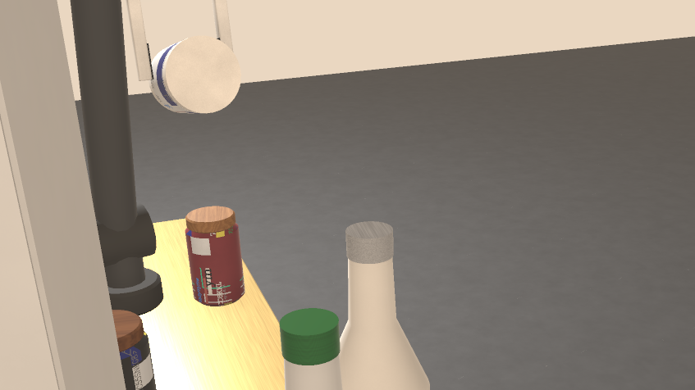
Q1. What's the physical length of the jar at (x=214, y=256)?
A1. Roughly 129 millimetres

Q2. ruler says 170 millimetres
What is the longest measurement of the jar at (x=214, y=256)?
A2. 170 millimetres

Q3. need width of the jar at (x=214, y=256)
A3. Roughly 86 millimetres

